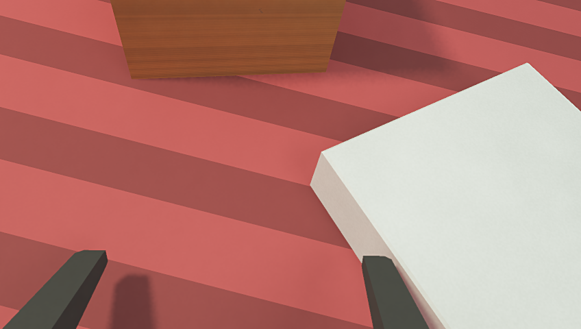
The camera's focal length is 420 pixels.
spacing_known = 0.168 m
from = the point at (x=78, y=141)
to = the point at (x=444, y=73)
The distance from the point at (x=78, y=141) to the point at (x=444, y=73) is 0.168 m.
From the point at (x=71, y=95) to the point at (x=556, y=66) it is 0.236 m.
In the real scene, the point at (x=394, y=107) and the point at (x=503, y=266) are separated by 0.087 m, point to point.
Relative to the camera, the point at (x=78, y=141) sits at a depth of 0.161 m.
